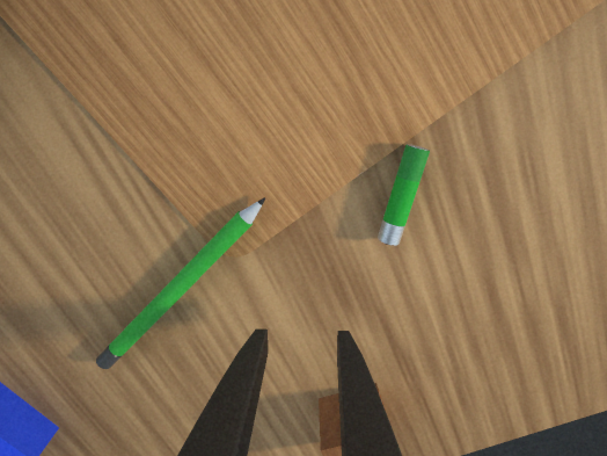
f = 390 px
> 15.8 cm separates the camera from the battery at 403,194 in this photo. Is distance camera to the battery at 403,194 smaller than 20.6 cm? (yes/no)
yes
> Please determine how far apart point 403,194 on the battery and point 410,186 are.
0.4 cm
